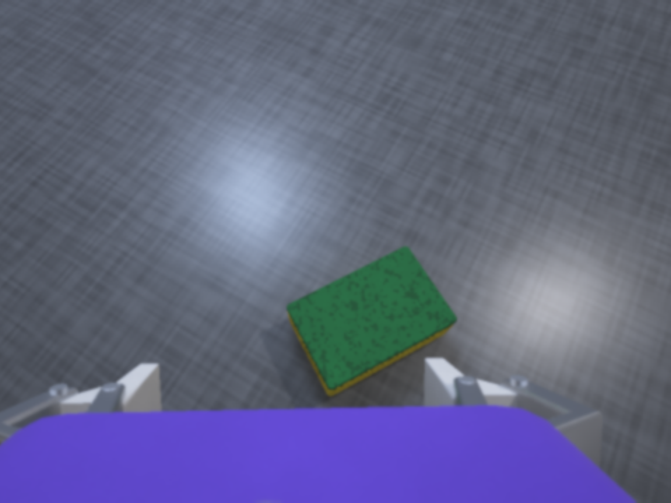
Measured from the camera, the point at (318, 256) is 14.4 inches away.
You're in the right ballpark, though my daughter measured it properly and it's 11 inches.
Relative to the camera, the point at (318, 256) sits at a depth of 11 inches.
